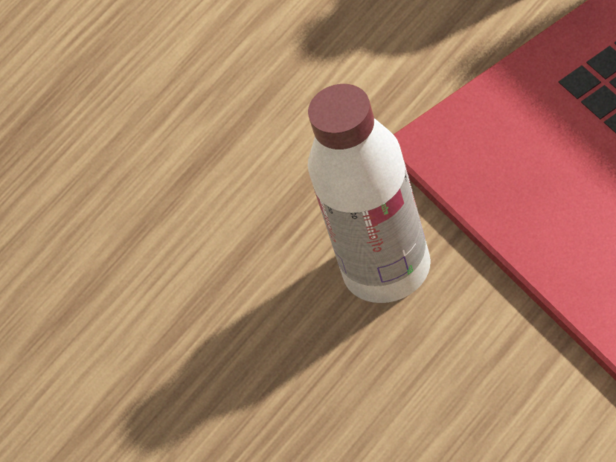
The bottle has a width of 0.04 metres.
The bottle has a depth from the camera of 1.1 metres.
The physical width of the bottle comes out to 0.04 metres.
